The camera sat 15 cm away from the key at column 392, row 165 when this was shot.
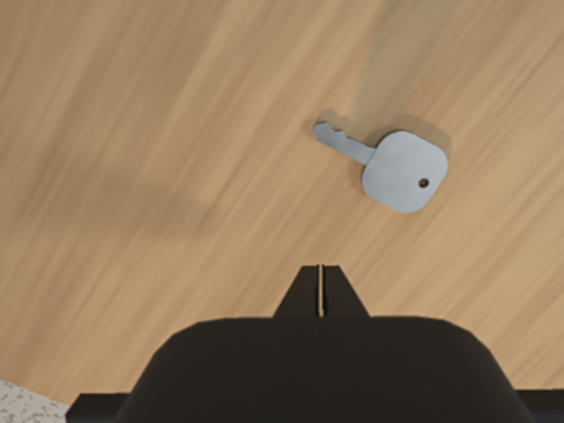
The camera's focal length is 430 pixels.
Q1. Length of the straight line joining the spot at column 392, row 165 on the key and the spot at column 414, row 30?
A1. about 4.6 cm

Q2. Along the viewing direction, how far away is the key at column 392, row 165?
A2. 15 cm

